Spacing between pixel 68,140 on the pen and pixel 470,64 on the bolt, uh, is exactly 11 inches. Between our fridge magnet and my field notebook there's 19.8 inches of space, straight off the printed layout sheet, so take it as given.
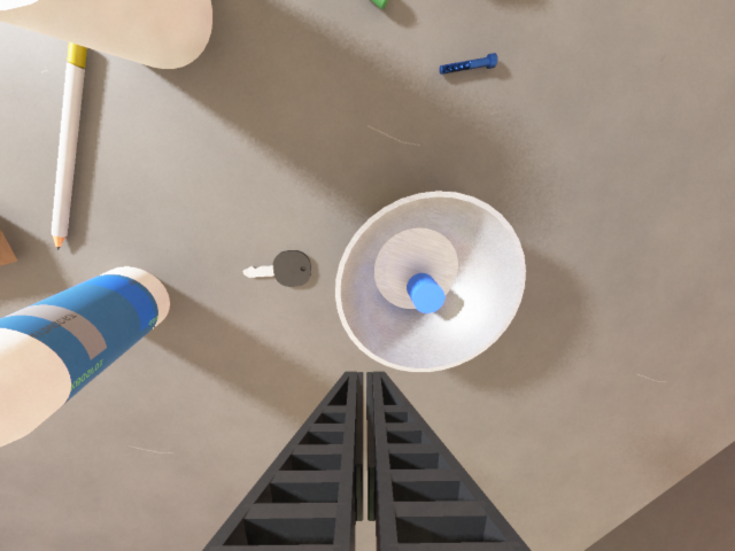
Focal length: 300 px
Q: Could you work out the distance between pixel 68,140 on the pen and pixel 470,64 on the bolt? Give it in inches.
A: 11
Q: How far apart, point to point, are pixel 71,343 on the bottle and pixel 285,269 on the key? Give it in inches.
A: 5.3
